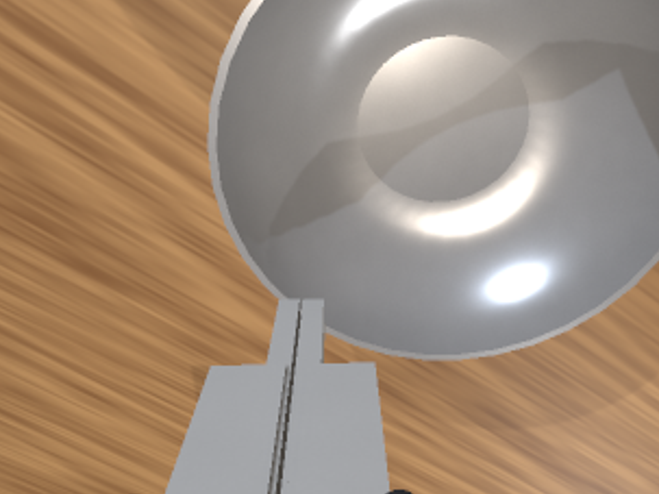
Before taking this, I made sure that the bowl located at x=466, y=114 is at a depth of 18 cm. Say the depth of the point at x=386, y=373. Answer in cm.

24 cm

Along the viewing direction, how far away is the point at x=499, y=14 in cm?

16 cm

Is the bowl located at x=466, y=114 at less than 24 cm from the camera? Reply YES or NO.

YES

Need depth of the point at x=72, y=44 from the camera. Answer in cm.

18 cm

